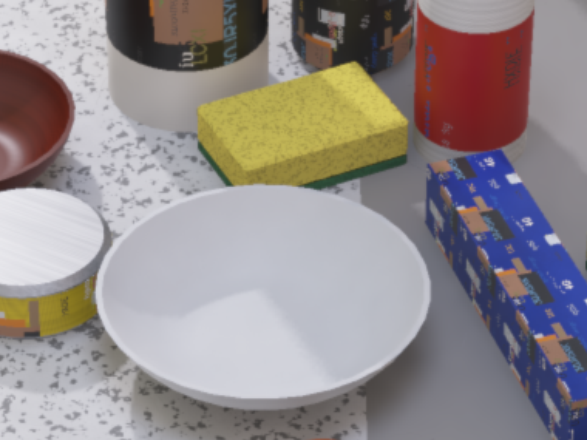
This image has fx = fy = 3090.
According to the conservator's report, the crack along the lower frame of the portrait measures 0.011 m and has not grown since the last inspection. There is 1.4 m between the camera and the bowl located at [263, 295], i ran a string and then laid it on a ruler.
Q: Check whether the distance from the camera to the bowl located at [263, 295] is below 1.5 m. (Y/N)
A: Y
